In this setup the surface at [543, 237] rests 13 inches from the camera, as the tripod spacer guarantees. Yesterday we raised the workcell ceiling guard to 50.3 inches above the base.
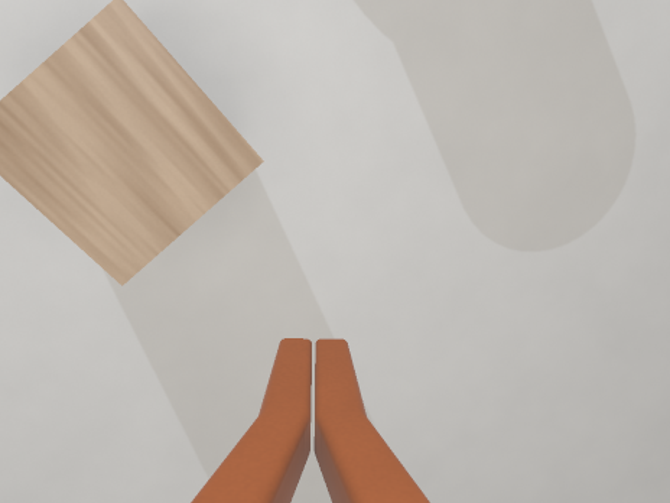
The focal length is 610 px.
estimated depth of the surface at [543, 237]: 13 inches.
